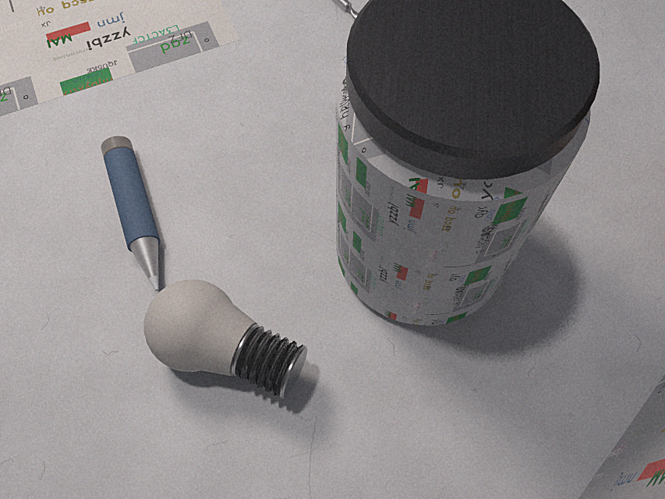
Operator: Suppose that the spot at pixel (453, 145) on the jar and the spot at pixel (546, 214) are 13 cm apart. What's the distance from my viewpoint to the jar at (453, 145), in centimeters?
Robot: 13.7
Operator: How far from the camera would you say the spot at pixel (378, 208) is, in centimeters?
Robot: 16.7
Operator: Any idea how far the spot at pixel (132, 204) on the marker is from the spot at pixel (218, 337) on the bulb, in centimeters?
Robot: 7.2
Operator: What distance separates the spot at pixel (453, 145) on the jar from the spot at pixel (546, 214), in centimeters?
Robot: 13
